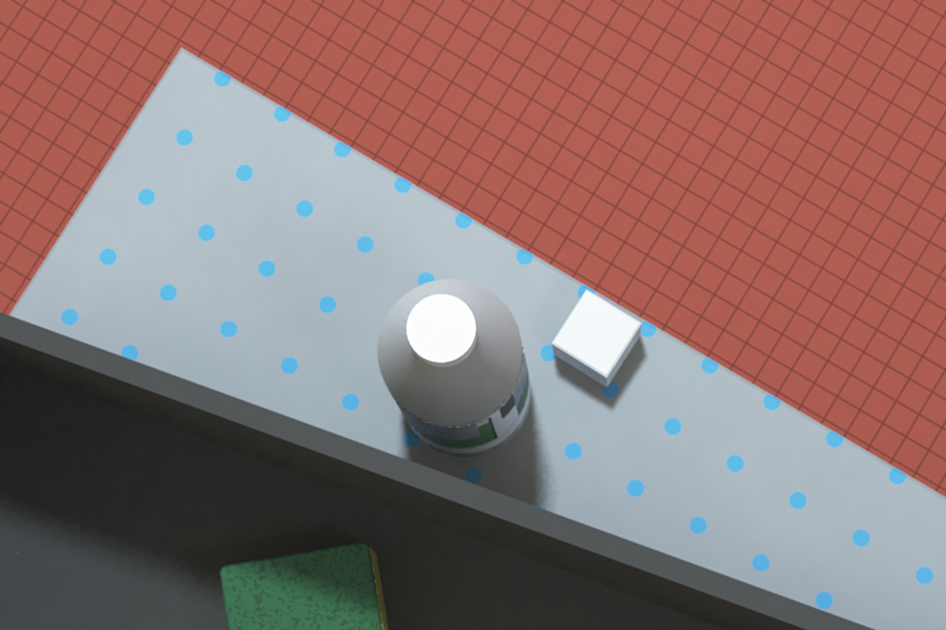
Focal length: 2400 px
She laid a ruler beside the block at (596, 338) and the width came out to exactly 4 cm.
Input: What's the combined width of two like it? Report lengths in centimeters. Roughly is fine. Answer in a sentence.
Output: It works out to 8 cm.
